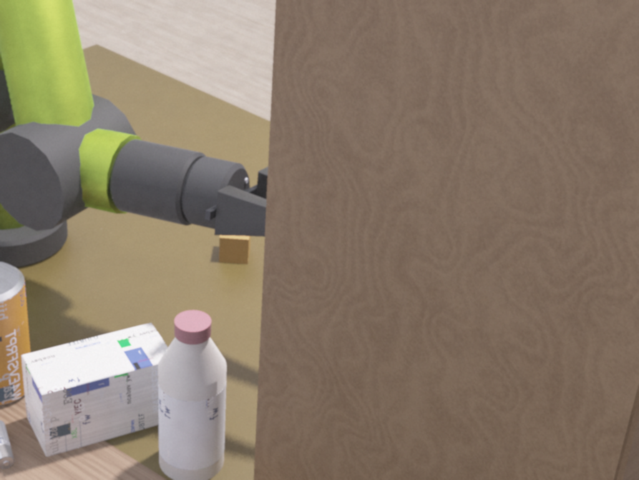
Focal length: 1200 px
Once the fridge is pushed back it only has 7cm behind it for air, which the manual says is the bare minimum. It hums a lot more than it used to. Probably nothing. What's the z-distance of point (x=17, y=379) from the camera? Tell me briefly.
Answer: Its depth is about 109.6cm.
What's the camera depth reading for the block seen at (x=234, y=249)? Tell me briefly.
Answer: Around 132.3cm.
